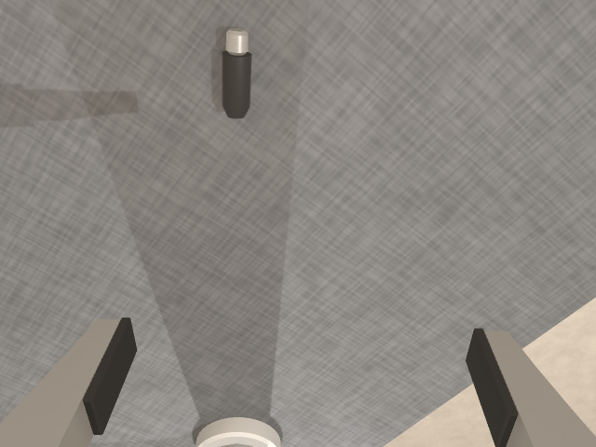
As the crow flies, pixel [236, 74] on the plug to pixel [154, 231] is 14.6 centimetres.
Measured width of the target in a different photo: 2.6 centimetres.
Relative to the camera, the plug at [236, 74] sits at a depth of 30.4 centimetres.
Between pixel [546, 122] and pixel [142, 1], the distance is 27.9 centimetres.
